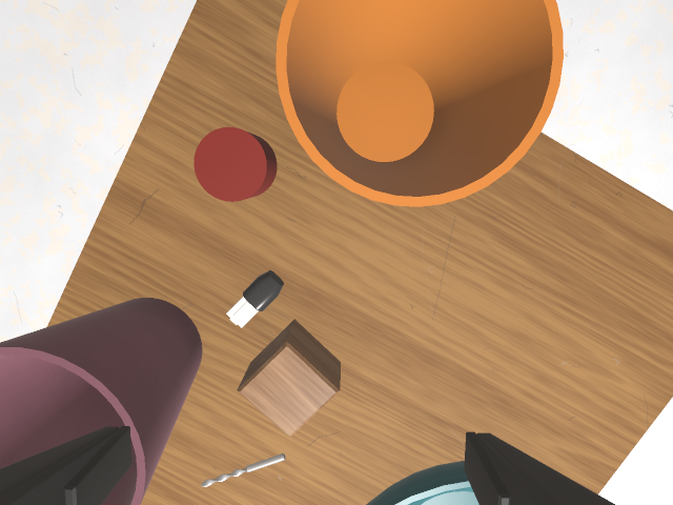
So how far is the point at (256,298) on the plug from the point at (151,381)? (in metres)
approx 0.072 metres

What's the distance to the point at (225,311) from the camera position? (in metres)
Somewhere near 0.257 metres.

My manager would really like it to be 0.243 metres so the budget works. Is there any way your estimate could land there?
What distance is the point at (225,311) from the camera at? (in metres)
Close to 0.257 metres.

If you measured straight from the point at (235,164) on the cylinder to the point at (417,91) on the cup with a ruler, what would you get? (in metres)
About 0.1 metres, straight-line.

